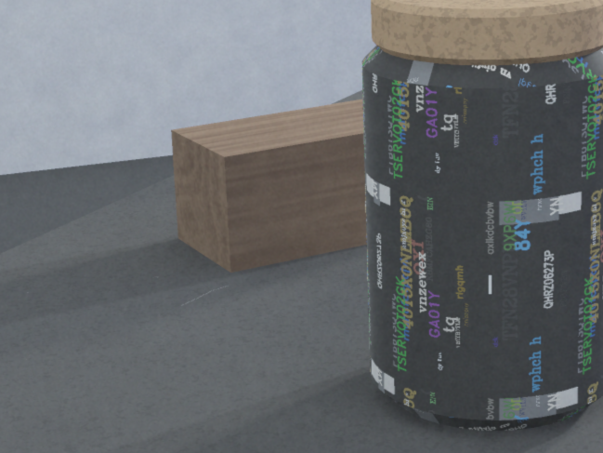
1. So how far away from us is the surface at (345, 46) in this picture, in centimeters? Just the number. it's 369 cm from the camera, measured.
369
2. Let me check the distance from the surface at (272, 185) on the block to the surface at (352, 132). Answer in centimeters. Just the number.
3
